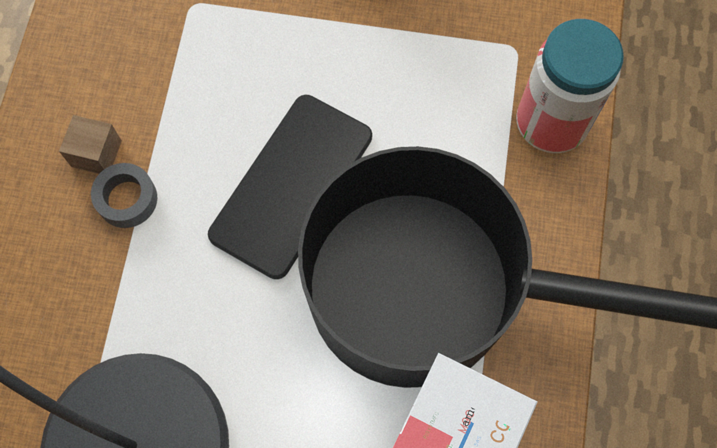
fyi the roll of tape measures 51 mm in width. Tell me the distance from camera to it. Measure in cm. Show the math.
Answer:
Actual span = 5.1 cm (given)
Edges: (98, 212), (150, 178)
Apparent span = √((150 − 98)² + (212 − 178)²) = 62 px
Focal length ≈ 910 px
Distance from the camera = focal length × actual span ÷ apparent span = 910 × 5.1 ÷ 62 = 74.9 cm
